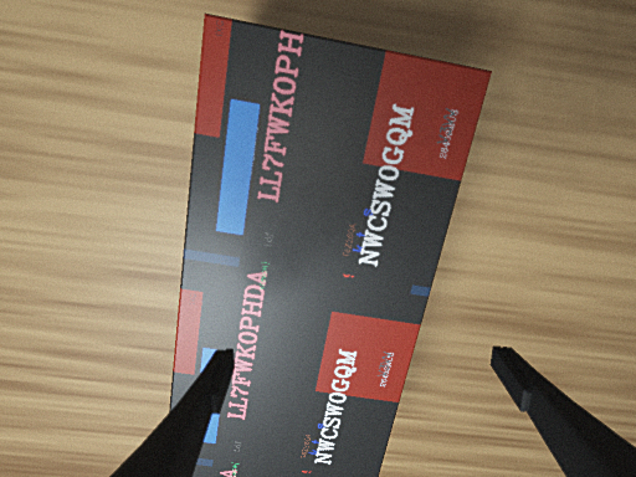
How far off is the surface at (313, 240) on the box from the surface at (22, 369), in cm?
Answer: 17.4 cm
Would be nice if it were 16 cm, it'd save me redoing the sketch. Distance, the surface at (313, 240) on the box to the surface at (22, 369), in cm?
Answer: 17.4 cm
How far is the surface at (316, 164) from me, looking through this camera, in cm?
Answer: 12 cm
